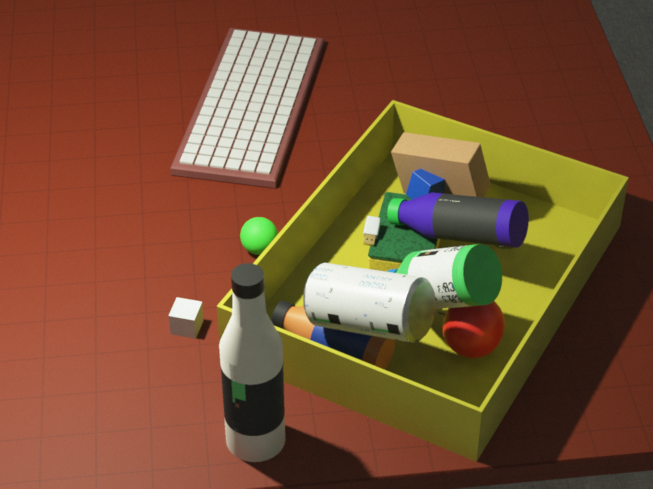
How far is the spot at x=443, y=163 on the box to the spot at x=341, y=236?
It's about 0.15 meters.
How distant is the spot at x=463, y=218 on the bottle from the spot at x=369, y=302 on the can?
It's about 0.19 meters.
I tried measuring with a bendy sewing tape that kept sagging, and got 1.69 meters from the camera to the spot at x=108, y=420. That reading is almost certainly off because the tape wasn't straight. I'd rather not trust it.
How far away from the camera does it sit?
Looks like 1.55 meters.
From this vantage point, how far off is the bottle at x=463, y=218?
I'd say 1.64 meters.
